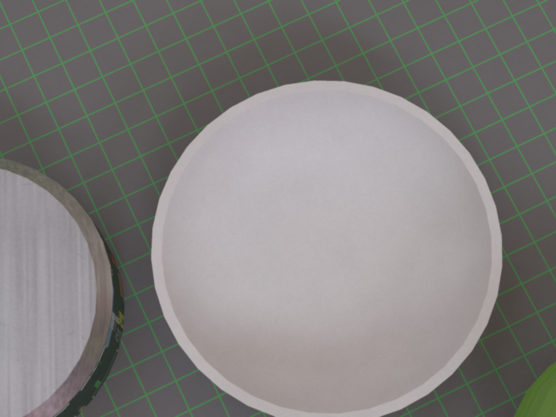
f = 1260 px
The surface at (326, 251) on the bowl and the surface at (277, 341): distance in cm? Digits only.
3.2
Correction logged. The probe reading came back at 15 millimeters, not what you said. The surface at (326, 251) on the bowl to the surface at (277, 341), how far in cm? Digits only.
1.5
